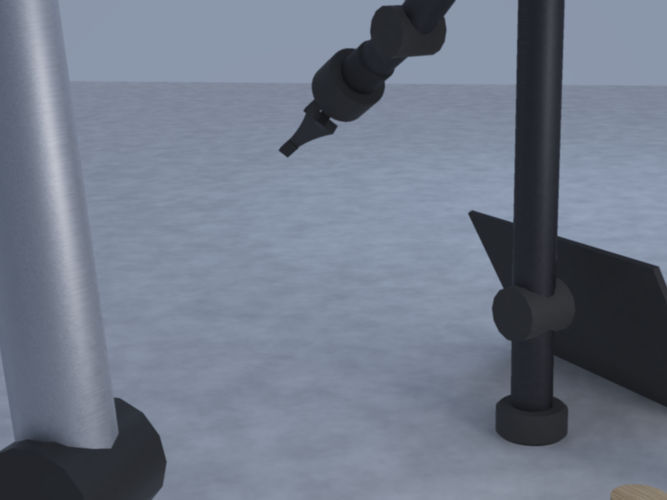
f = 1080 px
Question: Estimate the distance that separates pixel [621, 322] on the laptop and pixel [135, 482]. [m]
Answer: Approximately 0.662 meters

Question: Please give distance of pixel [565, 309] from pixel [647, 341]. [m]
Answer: Approximately 0.126 meters

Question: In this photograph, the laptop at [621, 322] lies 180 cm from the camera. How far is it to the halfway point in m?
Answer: 0.9 meters

